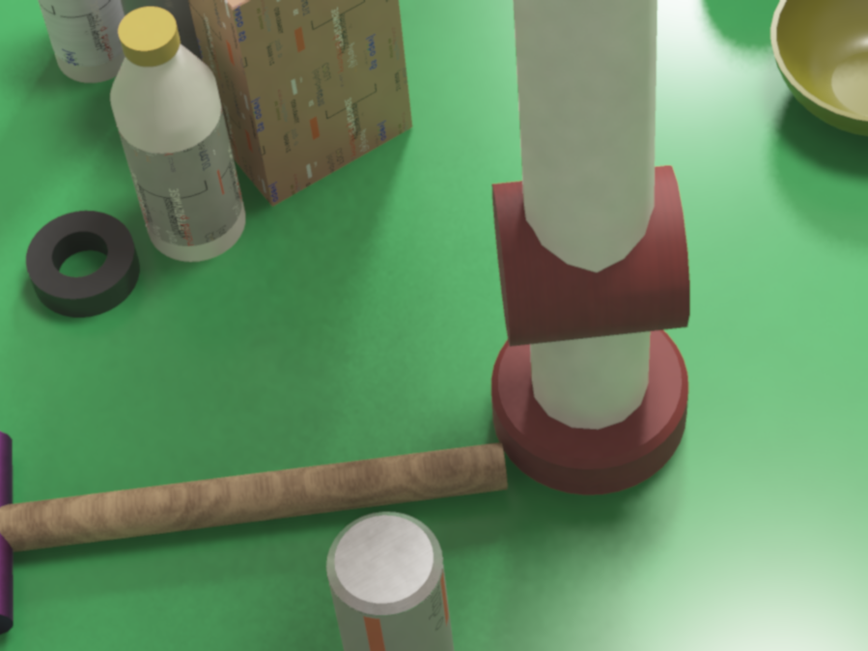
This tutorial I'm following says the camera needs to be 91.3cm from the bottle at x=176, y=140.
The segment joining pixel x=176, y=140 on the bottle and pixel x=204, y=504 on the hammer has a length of 19.4cm.
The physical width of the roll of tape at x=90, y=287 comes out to 6.1cm.
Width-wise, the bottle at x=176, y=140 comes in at 5.6cm.
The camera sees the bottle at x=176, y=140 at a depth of 116cm.
